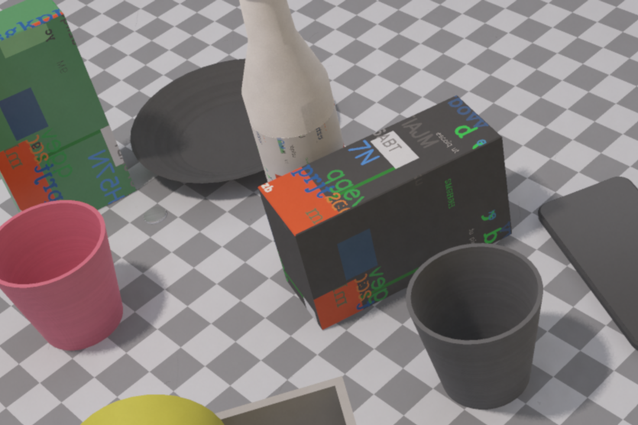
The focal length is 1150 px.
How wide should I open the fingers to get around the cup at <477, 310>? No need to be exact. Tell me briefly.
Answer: I'd put it at 0.08 m.
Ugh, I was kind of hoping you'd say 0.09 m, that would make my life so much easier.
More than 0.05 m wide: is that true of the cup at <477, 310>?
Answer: yes
